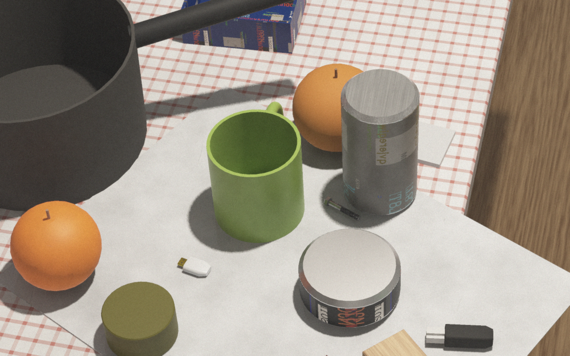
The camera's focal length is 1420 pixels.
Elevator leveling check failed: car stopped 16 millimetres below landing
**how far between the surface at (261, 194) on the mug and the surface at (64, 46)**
From the surface at (261, 194) on the mug to the surface at (64, 46) it is 309 millimetres.

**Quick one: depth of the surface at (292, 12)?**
The surface at (292, 12) has a depth from the camera of 1389 millimetres.

